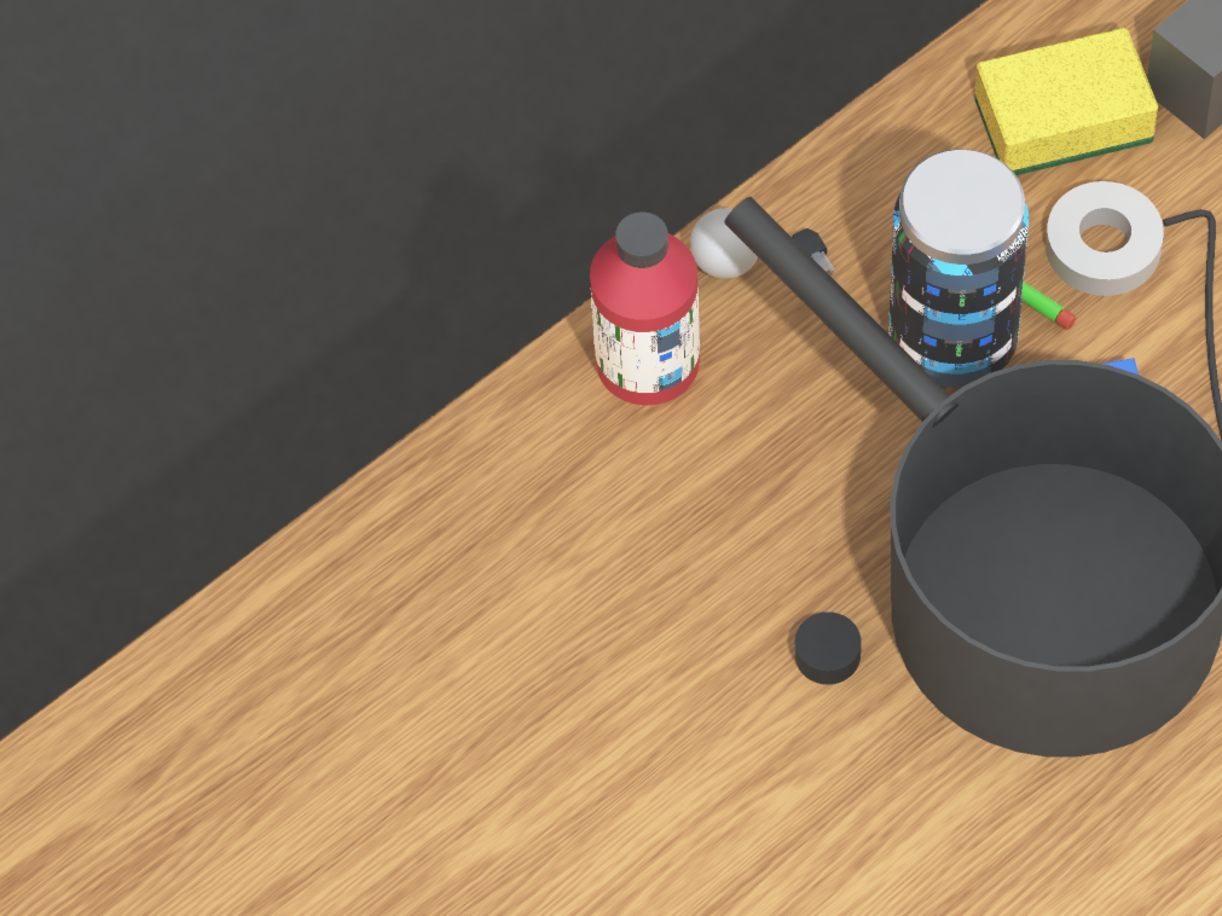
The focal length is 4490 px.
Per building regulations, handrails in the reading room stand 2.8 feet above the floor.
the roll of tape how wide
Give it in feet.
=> 0.2
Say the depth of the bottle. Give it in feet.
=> 8.5
